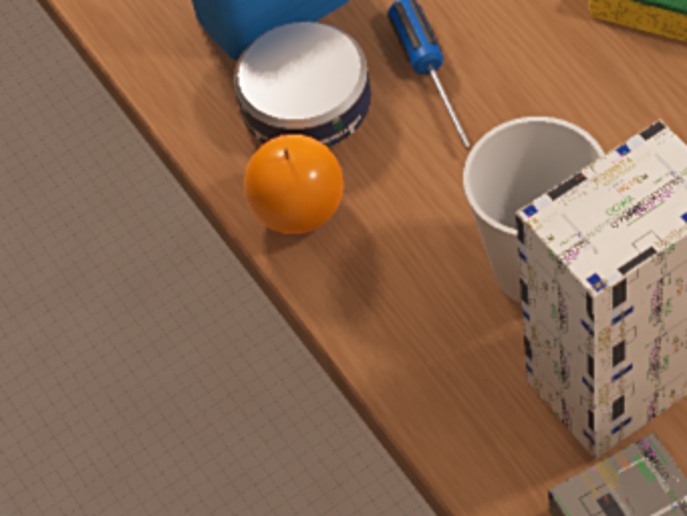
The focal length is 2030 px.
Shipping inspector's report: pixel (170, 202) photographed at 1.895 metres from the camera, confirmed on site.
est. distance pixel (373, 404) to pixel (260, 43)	0.222 metres
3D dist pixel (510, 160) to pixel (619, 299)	0.162 metres
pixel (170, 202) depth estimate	1.895 metres
